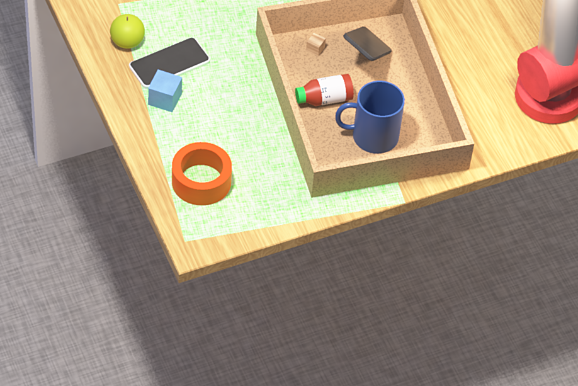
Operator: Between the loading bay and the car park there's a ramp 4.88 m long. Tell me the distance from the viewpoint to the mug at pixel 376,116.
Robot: 3.8 m
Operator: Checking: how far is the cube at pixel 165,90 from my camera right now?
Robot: 3.89 m
